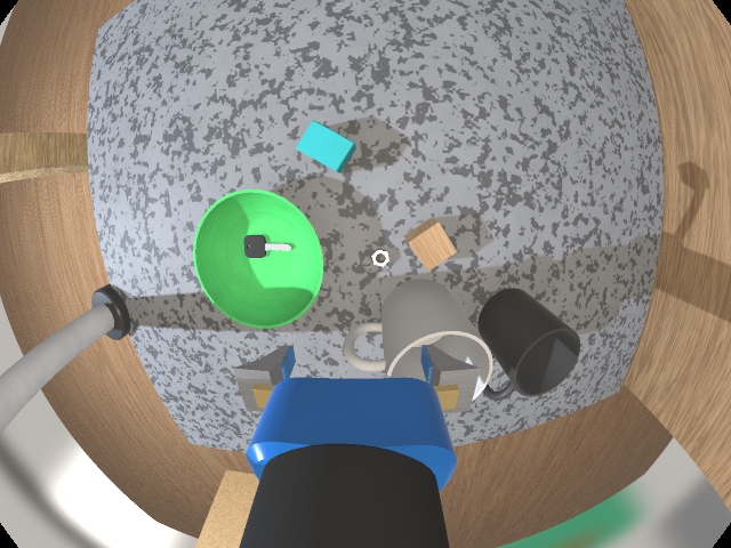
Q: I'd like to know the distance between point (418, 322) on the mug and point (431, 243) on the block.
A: That's roughly 7.8 centimetres.
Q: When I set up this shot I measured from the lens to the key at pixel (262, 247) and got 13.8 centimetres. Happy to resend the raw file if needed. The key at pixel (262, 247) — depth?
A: The stated value is 13.8 centimetres.
